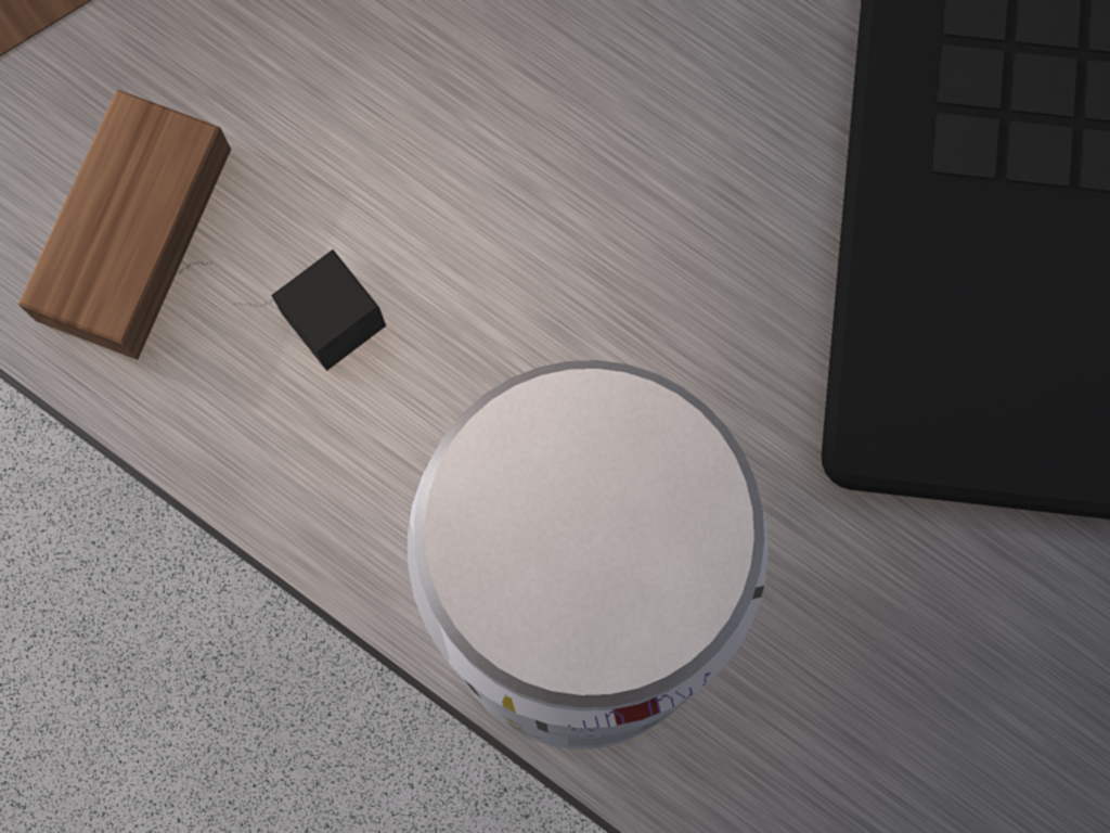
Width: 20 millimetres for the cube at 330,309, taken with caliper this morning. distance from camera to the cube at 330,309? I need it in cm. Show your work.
Physical size ≈ 2.0 cm (your figure)
Opposite edges: (298, 334), (361, 284)
Apparent size = sqrt((361 - 298)^2 + (334 - 284)^2) = 80 px
Focal length ≈ 1850 px
Distance from the camera = focal length * physical size / apparent size = 1850 * 2.0 / 80 = 46.2 cm
